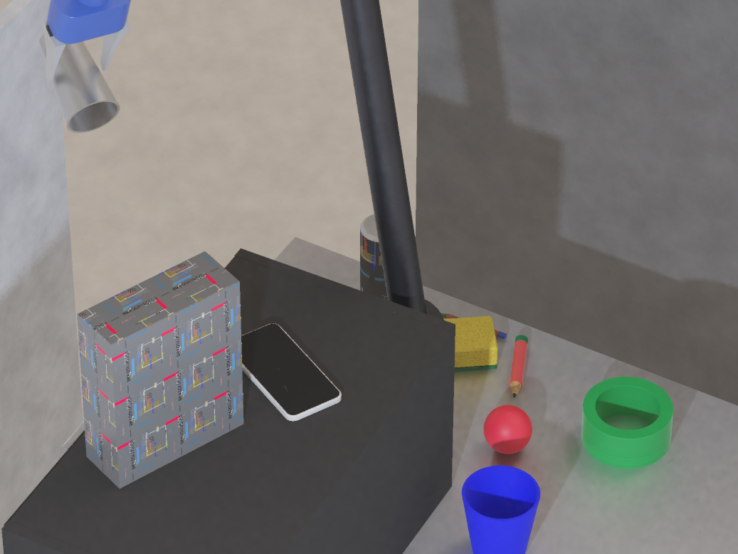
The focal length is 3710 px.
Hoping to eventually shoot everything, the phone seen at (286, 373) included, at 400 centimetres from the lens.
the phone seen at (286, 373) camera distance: 404 centimetres
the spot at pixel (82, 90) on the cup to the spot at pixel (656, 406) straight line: 76 centimetres
